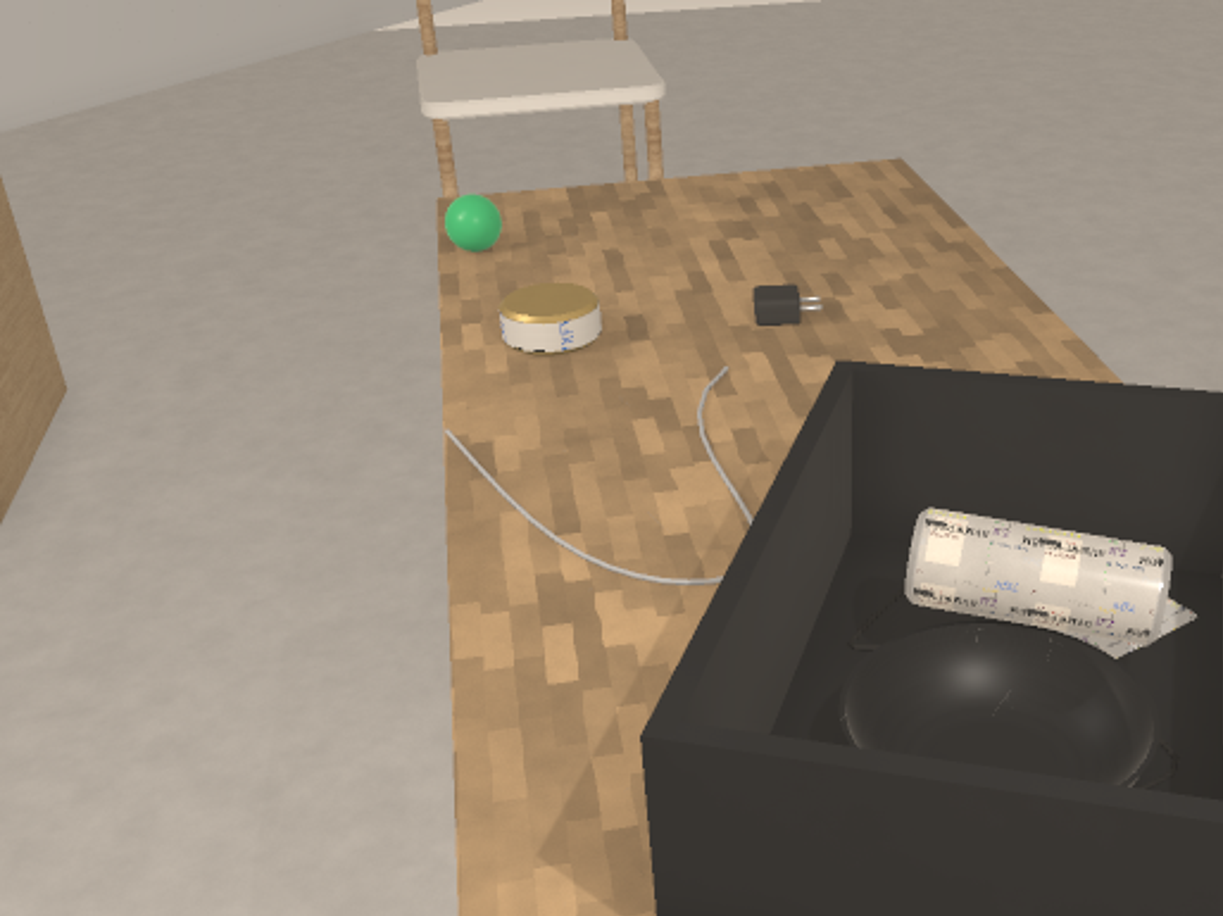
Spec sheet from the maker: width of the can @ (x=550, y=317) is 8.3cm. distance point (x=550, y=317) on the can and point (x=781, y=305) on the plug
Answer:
19.8cm.
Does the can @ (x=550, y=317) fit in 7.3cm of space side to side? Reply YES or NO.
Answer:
NO.
